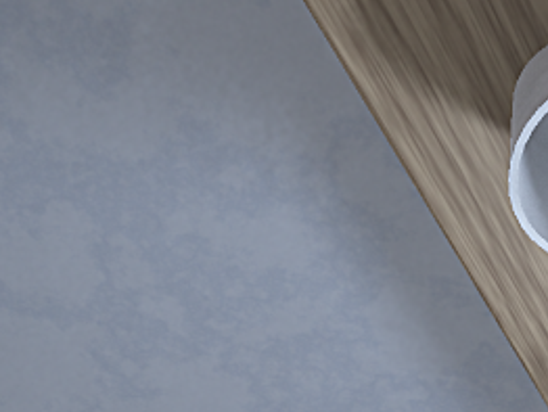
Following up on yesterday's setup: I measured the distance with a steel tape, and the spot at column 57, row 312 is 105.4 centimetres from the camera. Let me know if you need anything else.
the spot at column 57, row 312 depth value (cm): 105.4
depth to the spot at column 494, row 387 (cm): 101.9
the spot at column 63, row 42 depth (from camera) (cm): 87.1
